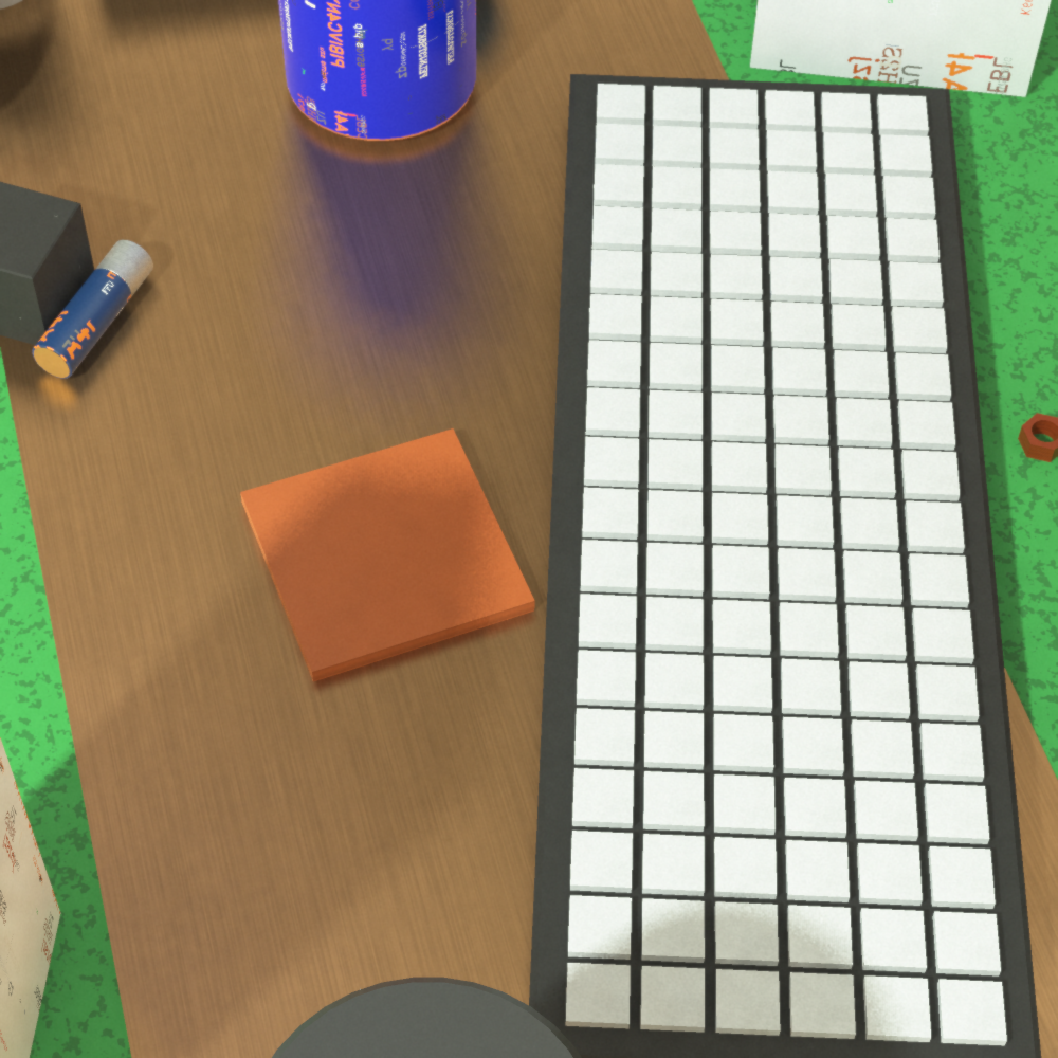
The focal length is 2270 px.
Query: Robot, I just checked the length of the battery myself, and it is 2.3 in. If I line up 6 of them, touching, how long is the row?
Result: That comes to 13.8 in.
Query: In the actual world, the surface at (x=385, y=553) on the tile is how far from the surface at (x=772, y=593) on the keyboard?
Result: I get 5.1 in.
